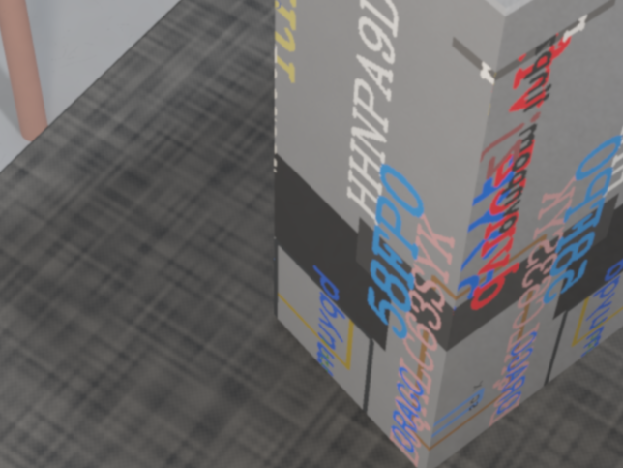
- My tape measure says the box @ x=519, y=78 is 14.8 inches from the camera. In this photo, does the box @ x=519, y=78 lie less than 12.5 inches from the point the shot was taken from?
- no
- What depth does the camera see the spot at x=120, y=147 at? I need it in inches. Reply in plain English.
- Seen from the camera, the spot at x=120, y=147 lies at a depth of 24.3 inches.
